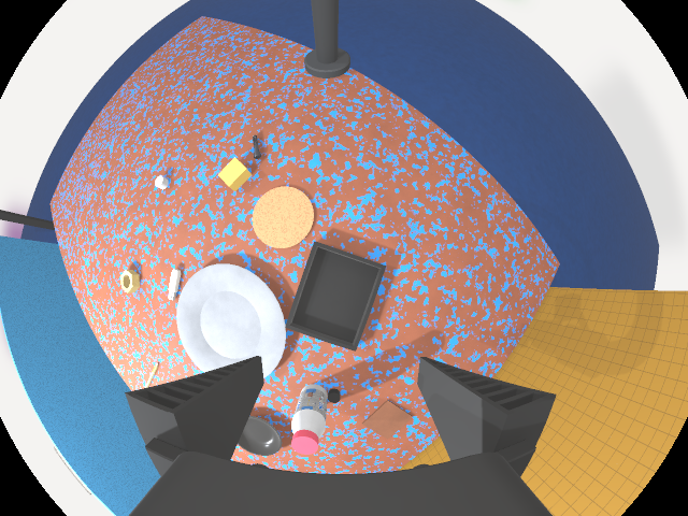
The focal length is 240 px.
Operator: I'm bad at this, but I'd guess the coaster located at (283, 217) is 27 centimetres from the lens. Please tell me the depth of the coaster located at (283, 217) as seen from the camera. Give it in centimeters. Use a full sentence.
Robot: The distance from the camera to the coaster located at (283, 217) is 33.3 centimetres.
